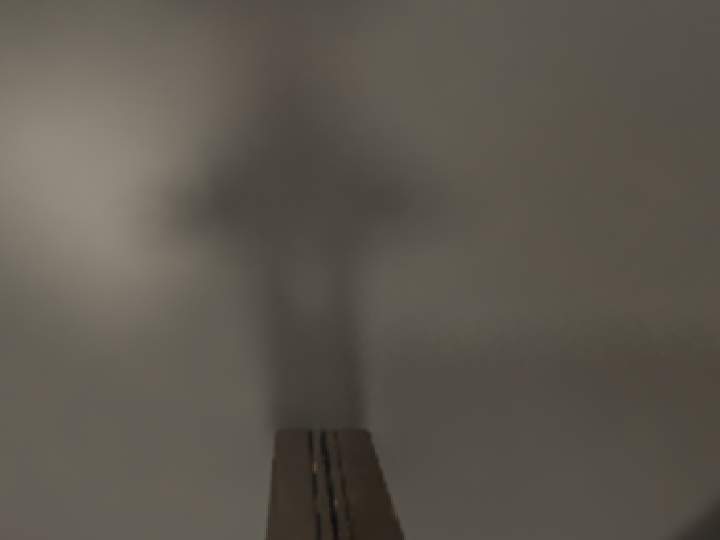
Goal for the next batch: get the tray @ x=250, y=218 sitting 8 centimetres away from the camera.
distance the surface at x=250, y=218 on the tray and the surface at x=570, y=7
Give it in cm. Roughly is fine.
5 centimetres

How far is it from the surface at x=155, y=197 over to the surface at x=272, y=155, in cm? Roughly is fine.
2 centimetres

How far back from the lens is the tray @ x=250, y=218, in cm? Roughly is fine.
9 centimetres

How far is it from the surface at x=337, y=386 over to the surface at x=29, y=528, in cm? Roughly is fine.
8 centimetres

